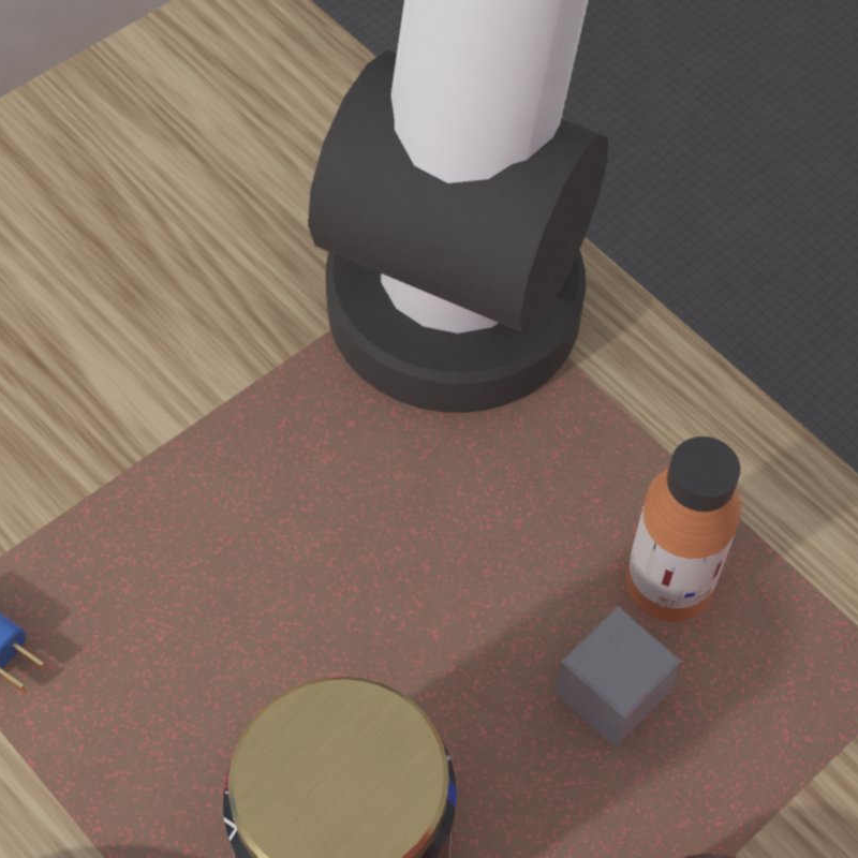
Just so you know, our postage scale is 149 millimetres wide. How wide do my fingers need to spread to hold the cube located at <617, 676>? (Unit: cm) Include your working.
Distance from the camera ≈ 74.5 cm
Edges: (580, 643), (653, 708)
Apparent size = √((653 − 580)² + (708 − 643)²) = 98 px
Focal length ≈ 1680 px
Physical size = distance from the camera × apparent size ÷ focal length = 74.5 × 98 ÷ 1680 = 4.3 cm
